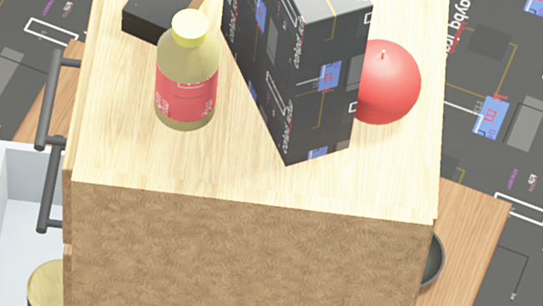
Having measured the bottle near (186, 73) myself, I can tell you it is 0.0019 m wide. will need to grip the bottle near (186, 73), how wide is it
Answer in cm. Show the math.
0.0019 m can't be right, so I'll go by the picture.
Depth ≈ 182.4 cm
Endpoints: (156, 68), (218, 71)
Size in the image = √((218 - 156)² + (71 - 68)²) = 62 px
Focal length ≈ 2170 px
True size = depth × size in the image / focal length = 182.4 × 62 / 2170 = 5.2 cm
